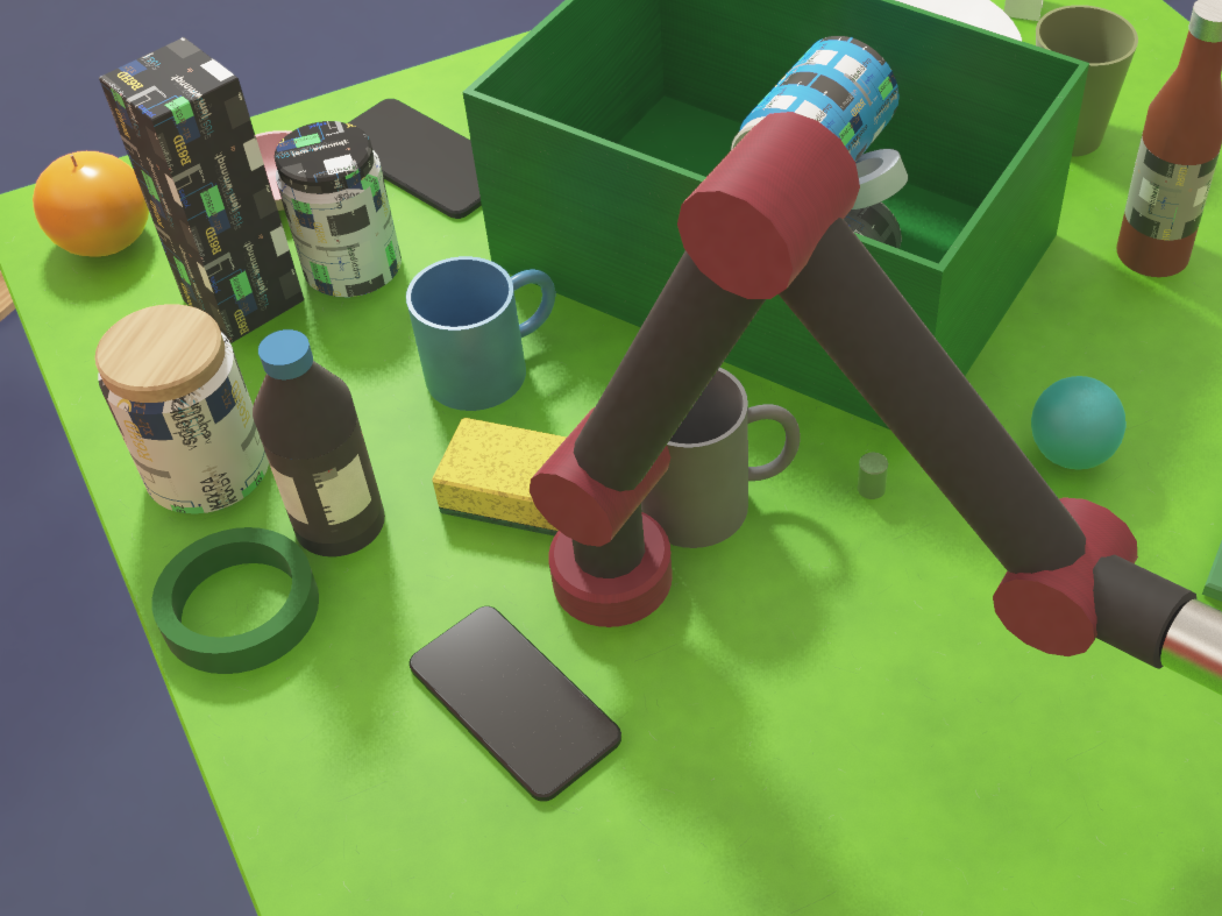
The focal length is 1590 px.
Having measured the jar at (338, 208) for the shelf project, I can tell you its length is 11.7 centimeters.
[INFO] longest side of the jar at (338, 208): 11.7 centimeters.
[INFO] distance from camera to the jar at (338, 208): 103.1 centimeters.
